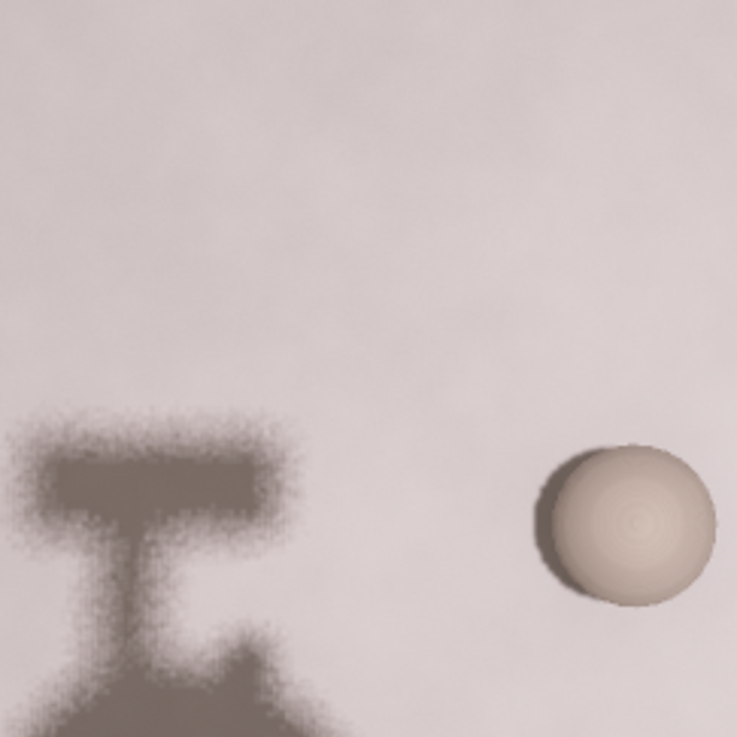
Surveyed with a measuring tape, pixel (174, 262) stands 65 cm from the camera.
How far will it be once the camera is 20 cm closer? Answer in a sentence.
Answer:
That would be 45 cm.
